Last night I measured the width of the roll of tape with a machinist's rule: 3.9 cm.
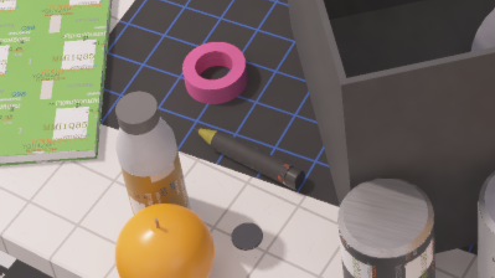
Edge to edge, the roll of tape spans 3.9 cm.
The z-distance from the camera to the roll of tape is 94.6 cm.
